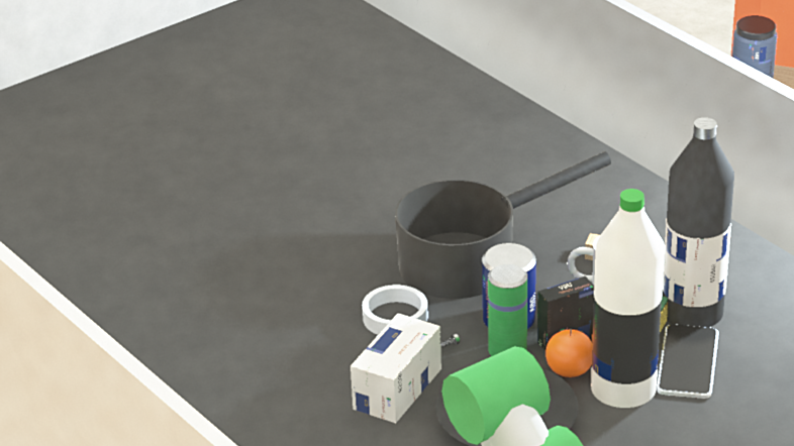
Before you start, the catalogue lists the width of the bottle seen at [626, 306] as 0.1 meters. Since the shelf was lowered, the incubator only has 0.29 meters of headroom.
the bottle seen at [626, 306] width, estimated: 0.1 meters
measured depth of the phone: 3.23 meters
